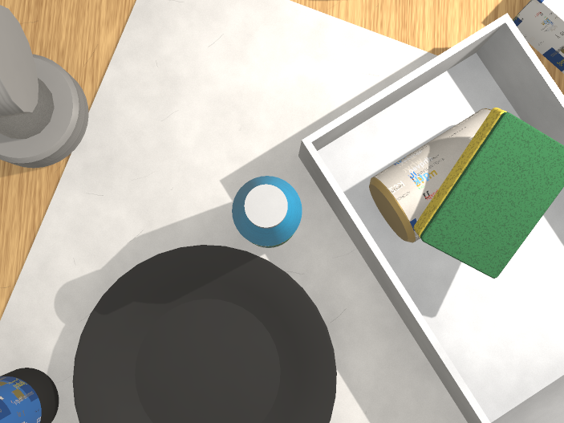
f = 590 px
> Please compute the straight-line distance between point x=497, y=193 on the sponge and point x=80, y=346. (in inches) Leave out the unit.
14.4
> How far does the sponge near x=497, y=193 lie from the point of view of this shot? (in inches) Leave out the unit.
17.7
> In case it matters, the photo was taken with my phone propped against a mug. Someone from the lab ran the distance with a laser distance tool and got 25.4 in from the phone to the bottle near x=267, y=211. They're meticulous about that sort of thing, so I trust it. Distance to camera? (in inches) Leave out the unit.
25.4
